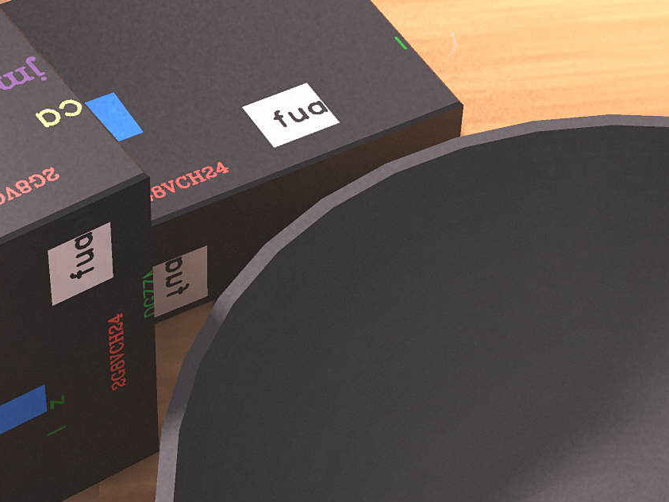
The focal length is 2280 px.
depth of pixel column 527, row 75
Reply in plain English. The depth of pixel column 527, row 75 is 526 mm.
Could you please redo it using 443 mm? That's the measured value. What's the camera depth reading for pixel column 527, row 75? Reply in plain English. Pixel column 527, row 75 has a depth from the camera of 443 mm.
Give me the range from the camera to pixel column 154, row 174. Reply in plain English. Pixel column 154, row 174 is at a depth of 384 mm.
